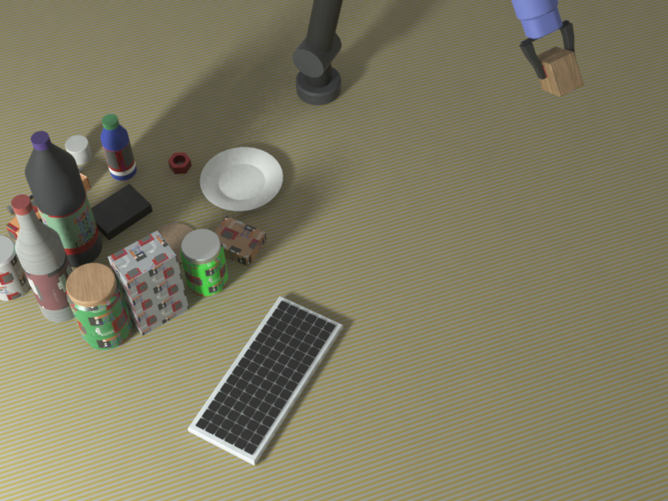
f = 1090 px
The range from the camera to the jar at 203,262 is 6 feet.
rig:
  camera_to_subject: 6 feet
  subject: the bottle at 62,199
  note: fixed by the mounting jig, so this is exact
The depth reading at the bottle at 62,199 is 6 feet.
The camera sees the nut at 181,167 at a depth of 7 feet.
